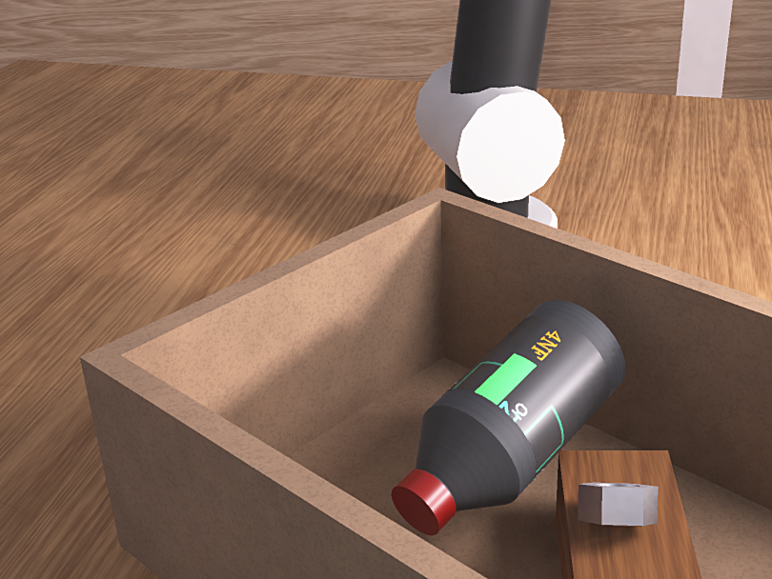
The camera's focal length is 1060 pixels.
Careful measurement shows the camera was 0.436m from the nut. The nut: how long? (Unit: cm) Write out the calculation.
Depth: about 43.6 cm (your figure)
Edge pixels: (579, 503), (657, 505)
Apparent span = sqrt((657 - 579)^2 + (505 - 503)^2) = 78 px
Actual span = depth * apparent span / focal length = 43.6 * 78 / 1060 = 3.2 cm
